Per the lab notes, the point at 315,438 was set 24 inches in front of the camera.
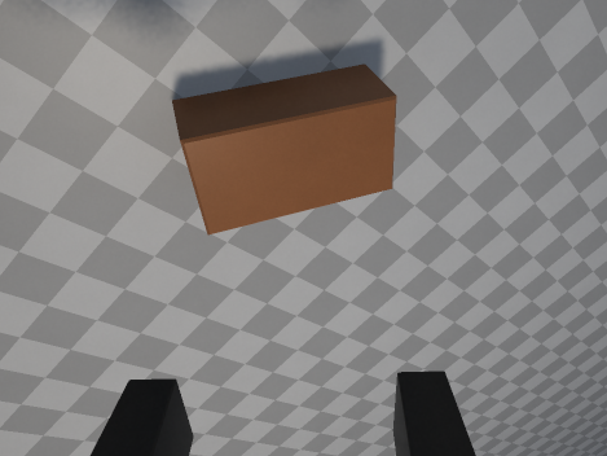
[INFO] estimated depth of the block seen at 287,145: 10.6 inches.
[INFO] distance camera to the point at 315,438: 24 inches.
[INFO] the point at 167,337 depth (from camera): 16.4 inches.
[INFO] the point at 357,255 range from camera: 16.5 inches.
